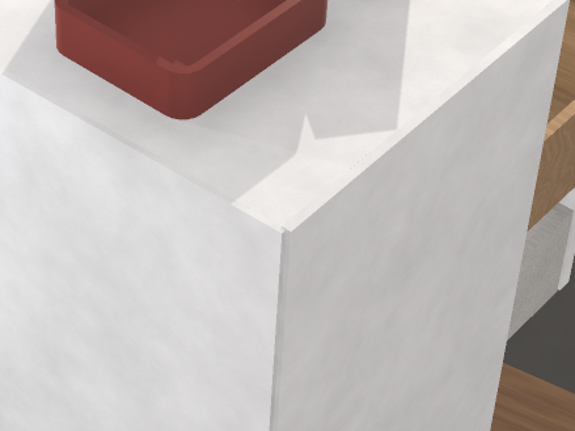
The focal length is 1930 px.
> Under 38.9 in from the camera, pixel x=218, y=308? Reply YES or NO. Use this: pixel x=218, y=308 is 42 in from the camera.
NO
